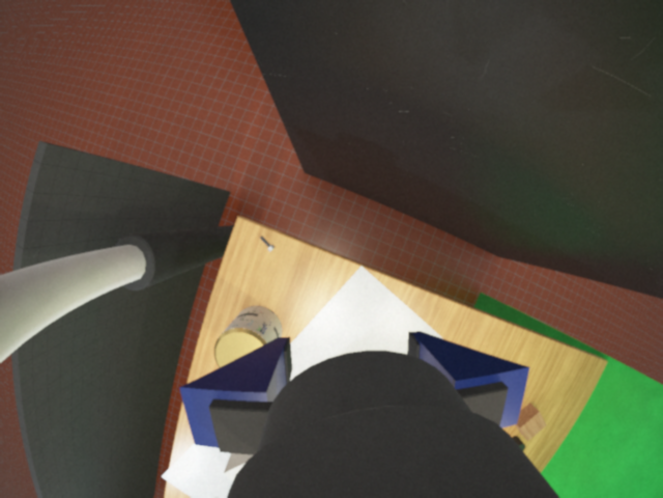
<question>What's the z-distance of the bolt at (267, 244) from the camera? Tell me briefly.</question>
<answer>About 0.45 meters.</answer>
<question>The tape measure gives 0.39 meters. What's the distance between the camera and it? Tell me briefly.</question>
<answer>That's given as 0.39 meters.</answer>
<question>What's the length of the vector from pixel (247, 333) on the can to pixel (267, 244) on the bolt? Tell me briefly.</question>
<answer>It comes to 0.122 meters.</answer>
